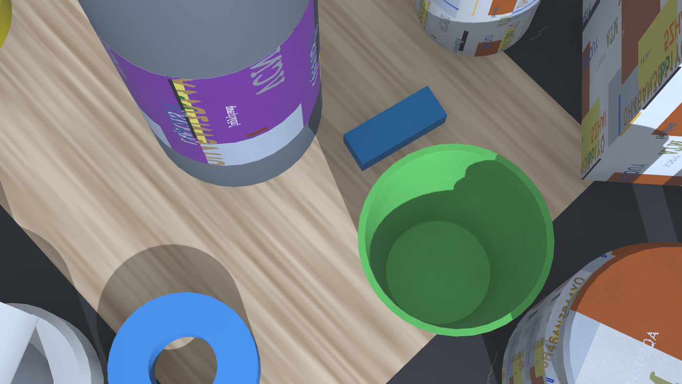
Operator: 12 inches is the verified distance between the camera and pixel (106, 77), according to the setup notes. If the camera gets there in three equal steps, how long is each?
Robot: 4 inches
